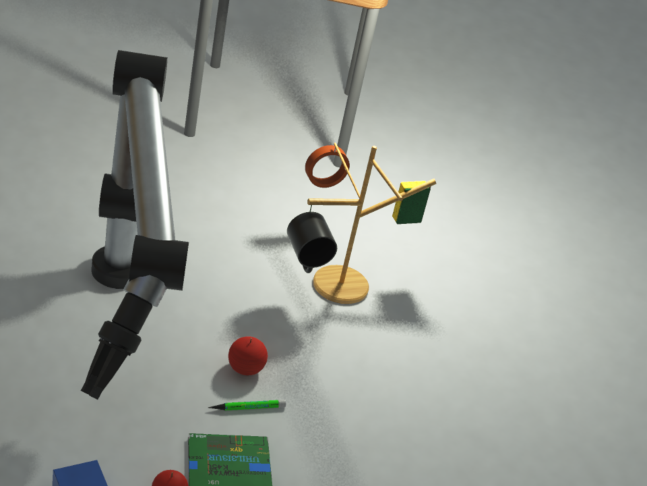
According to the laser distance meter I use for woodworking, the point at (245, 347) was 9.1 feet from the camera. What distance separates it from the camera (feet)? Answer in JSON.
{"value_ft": 9.1}

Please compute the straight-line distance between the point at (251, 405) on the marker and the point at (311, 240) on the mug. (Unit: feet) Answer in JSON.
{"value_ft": 1.7}

